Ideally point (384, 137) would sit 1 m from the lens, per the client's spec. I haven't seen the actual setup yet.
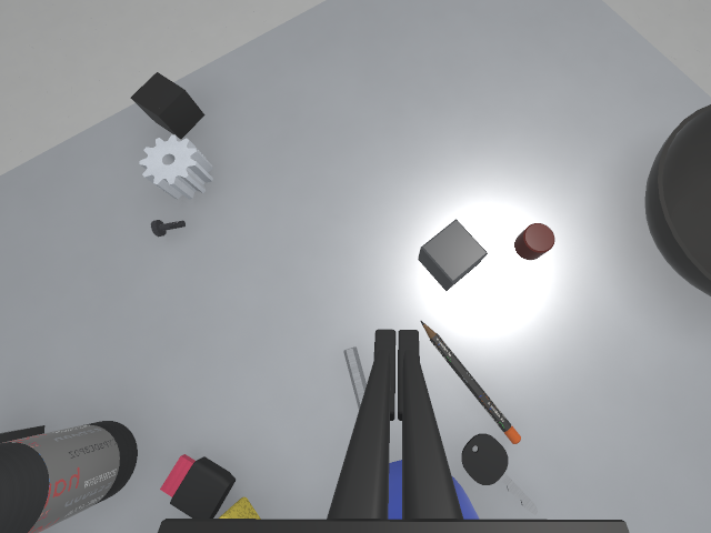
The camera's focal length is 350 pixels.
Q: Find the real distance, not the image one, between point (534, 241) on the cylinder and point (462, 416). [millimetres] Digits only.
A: 128
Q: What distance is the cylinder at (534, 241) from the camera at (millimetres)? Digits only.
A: 224
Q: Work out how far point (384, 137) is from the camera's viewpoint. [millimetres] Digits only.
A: 281
